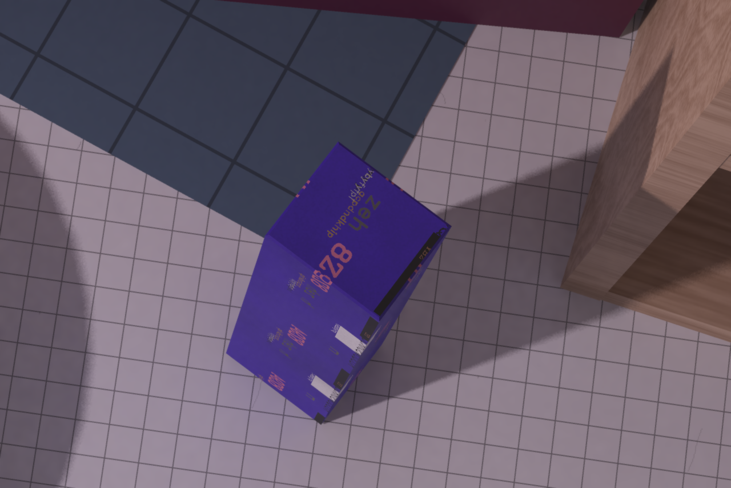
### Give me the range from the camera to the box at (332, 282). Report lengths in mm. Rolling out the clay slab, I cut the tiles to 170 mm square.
942 mm.

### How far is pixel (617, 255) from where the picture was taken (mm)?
1085 mm.

